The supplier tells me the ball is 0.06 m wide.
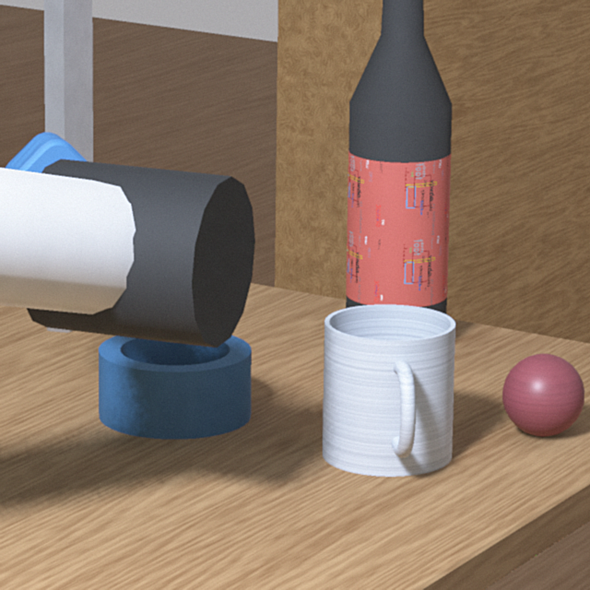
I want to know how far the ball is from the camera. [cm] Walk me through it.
Real span ≈ 6.0 cm (from the question)
Opposite edges: (502, 395), (584, 395)
Apparent span = 584 - 502 = 82 px
Focal length ≈ 3060 px
Depth = focal length × real span / apparent span = 3060 × 6.0 / 82 = 223.9 cm
